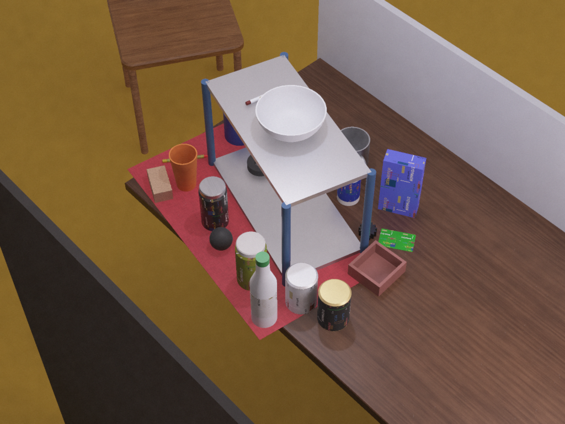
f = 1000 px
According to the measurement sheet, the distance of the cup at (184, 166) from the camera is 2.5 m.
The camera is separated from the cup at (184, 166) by 2.5 m.
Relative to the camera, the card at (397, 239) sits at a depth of 2.49 m.
